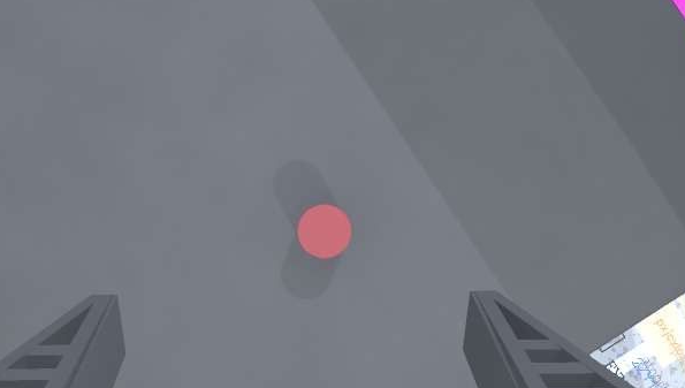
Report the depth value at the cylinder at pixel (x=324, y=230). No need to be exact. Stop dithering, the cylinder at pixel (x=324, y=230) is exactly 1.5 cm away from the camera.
Roughly 37 cm. The 1.5 cm figure must have the wrong number or unit.
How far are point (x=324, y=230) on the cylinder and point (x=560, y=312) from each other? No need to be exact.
Approximately 16 cm.
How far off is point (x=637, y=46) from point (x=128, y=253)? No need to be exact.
Approximately 34 cm.
